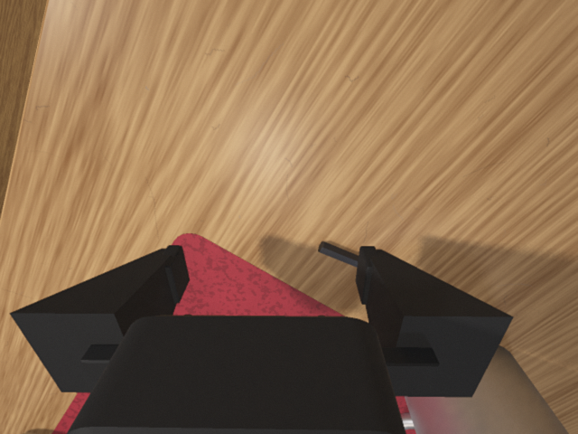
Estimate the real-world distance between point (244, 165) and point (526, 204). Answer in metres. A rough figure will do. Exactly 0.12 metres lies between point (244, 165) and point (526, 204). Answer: 0.12 metres
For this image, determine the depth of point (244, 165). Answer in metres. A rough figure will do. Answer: 0.12 metres
